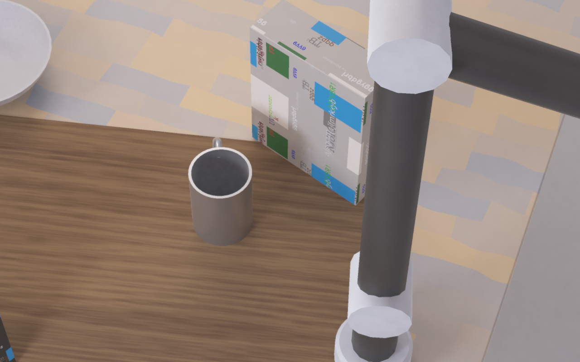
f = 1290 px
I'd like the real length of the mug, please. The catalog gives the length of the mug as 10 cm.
10 cm.
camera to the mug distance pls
120 cm.
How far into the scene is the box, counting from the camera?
114 cm.
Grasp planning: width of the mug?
6 cm.
